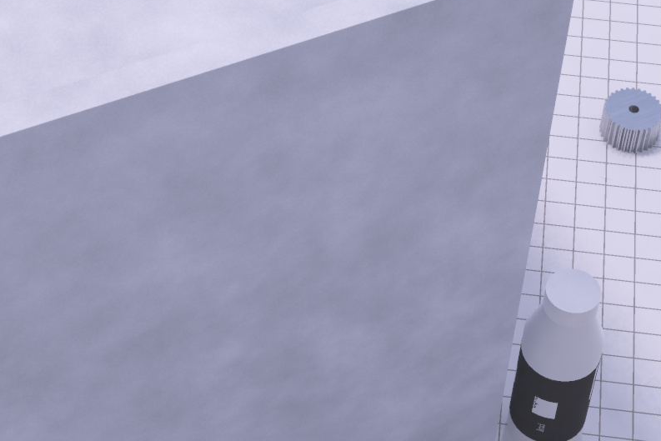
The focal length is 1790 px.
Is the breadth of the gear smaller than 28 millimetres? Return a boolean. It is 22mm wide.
True
